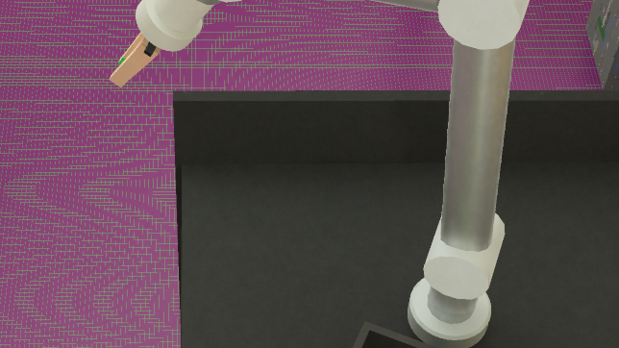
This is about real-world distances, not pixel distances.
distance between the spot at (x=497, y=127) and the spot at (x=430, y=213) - 0.46 meters.
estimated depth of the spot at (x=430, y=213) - 1.87 meters.
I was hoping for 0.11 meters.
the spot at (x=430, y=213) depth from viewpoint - 1.87 meters.
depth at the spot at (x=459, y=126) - 1.43 meters.
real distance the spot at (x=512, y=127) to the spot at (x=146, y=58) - 0.62 meters.
